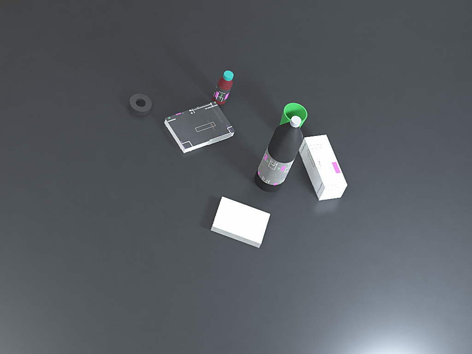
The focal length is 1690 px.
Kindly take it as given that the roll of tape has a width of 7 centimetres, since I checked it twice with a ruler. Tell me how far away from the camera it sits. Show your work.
Real size = 7.0 cm (your figure)
Edge pixels: (129, 101), (150, 108)
Apparent size = √((150 − 129)² + (108 − 101)²) = 22 px
Depth = focal length × real size ÷ apparent size = 1690 × 7.0 ÷ 22 = 537.7 cm
